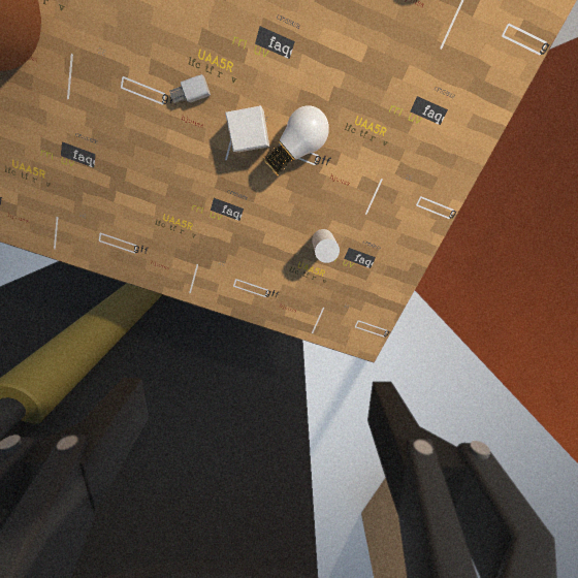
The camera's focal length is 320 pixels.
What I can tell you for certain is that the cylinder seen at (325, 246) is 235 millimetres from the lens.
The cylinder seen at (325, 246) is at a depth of 235 millimetres.
